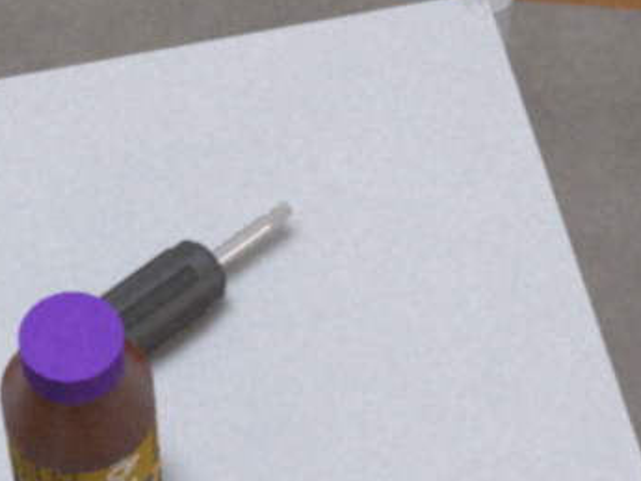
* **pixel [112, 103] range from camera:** 95 centimetres
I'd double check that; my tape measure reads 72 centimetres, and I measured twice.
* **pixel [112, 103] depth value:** 72 centimetres
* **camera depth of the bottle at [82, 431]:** 60 centimetres
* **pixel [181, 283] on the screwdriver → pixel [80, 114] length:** 7 centimetres
